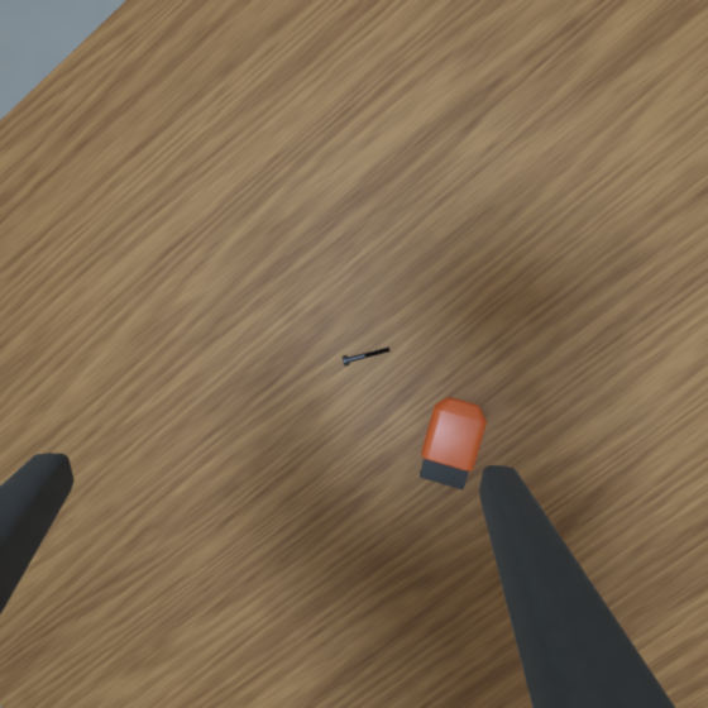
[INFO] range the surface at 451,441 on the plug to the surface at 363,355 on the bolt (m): 0.062
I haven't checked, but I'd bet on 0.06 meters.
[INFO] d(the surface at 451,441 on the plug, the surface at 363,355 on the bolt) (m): 0.062
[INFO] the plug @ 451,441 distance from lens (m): 0.293
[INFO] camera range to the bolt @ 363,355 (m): 0.308
